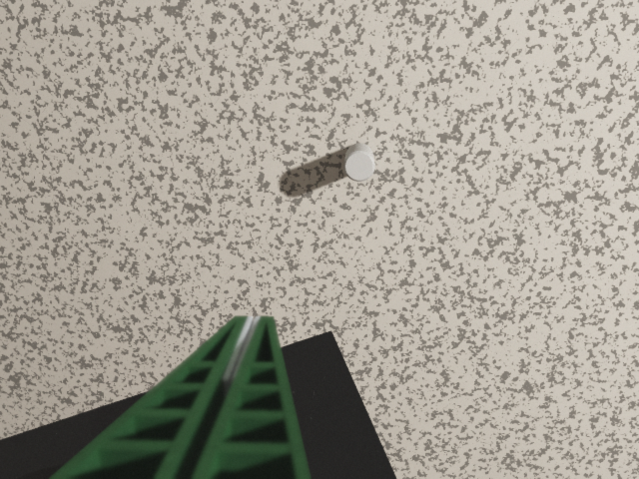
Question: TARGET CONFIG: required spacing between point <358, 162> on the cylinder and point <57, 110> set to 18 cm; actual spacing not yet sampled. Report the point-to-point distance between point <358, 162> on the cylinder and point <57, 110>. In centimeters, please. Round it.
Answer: approx. 24 cm

